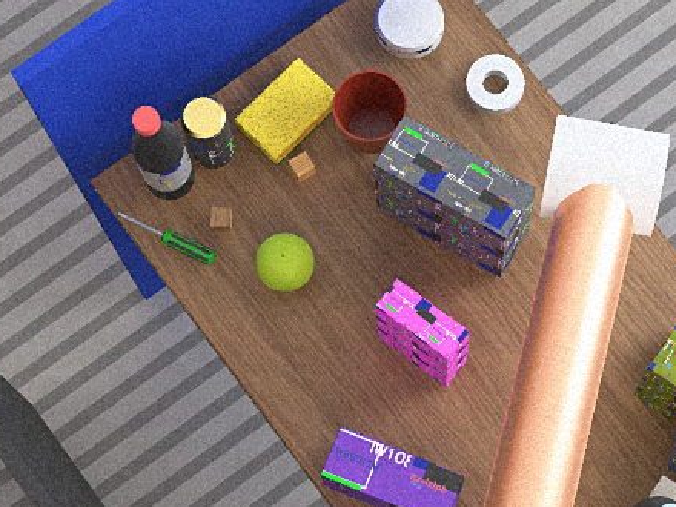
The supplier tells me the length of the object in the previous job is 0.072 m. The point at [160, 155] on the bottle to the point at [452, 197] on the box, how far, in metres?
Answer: They're about 0.34 m apart.
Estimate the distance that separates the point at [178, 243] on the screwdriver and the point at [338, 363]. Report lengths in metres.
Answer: My estimate is 0.24 m.
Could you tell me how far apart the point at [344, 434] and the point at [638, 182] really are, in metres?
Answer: About 0.56 m.
